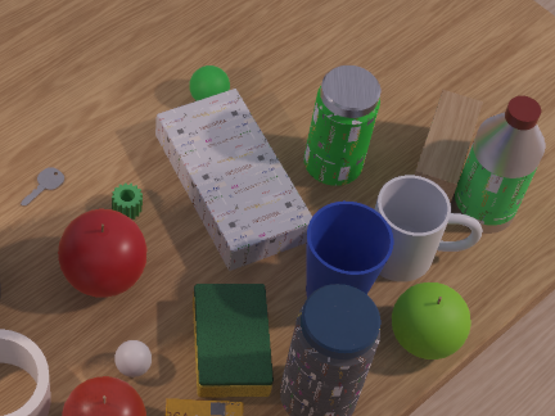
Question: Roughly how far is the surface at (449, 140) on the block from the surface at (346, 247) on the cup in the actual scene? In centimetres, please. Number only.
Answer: 16

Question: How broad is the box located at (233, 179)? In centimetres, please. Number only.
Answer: 10

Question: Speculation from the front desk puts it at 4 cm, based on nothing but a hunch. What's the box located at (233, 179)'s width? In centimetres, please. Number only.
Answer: 10

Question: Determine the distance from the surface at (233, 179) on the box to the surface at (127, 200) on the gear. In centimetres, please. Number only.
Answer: 11

